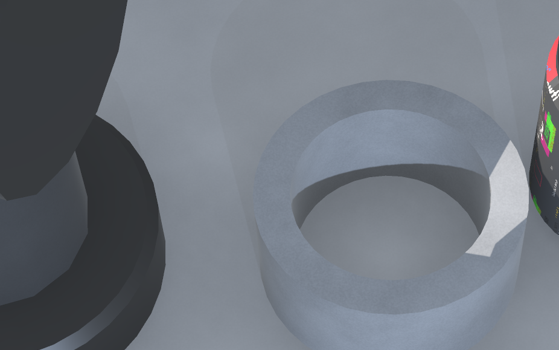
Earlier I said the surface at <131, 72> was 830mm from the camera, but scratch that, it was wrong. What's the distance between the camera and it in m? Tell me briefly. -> It's roughly 0.708 m from the lens.
